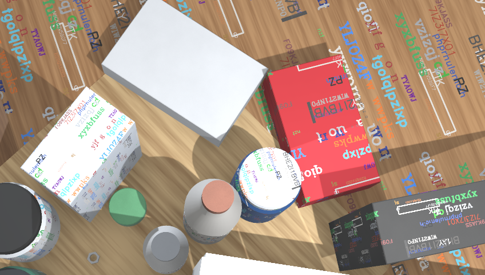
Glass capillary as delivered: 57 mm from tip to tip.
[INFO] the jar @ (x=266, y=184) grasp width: 70 mm
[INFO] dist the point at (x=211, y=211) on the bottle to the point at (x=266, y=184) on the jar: 118 mm
